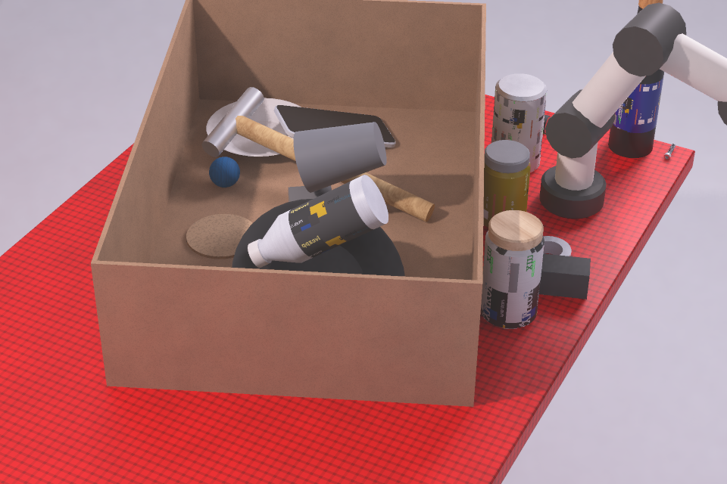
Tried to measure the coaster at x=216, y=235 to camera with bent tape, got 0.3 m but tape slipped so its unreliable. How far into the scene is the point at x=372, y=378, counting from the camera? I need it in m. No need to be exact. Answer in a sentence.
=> The camera sees the point at x=372, y=378 at a depth of 1.6 m.
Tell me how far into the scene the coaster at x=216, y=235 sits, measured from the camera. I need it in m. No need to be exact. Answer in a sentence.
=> Measured from the camera, the coaster at x=216, y=235 is 1.8 m away.
